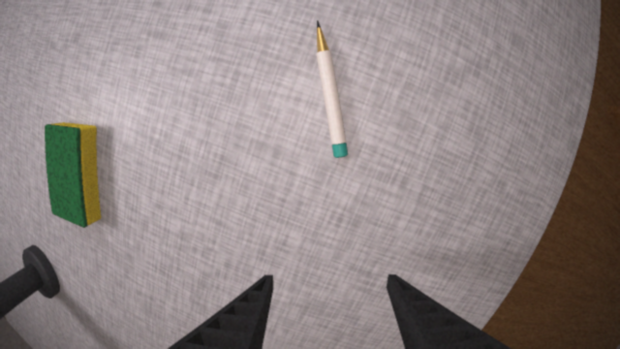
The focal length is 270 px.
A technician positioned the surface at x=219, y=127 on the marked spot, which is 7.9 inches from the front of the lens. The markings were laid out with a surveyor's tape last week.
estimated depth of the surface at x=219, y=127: 7.9 inches.
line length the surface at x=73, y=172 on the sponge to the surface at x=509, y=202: 15.6 inches.
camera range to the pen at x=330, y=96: 7.1 inches.
